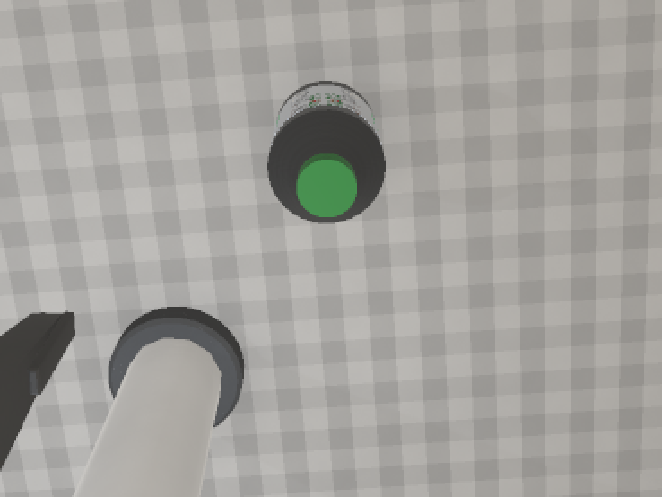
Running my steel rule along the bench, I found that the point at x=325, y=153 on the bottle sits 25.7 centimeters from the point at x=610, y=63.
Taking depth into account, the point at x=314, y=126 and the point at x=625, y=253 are 30.2 centimeters apart.
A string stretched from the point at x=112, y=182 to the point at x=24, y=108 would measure 8.5 centimeters.
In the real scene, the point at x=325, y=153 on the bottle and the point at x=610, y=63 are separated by 25.7 centimeters, point to point.
